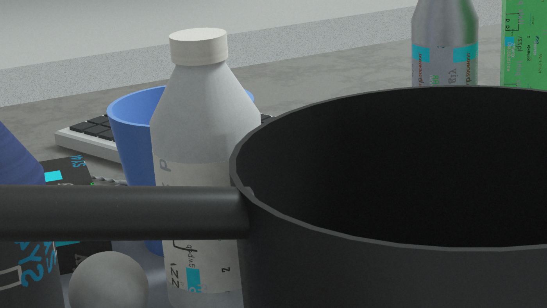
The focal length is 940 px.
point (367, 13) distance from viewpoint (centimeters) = 573
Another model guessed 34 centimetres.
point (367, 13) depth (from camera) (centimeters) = 573
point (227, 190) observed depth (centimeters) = 38
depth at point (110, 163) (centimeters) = 75
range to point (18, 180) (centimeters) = 41
